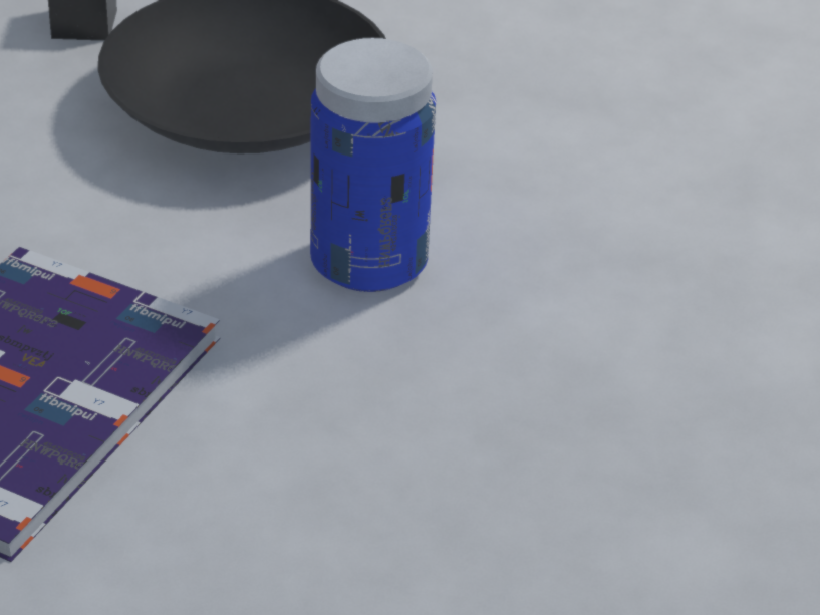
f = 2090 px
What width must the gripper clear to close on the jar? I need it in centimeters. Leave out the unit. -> 6
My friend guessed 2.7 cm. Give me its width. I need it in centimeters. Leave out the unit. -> 6
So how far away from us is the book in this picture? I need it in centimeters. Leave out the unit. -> 99.9
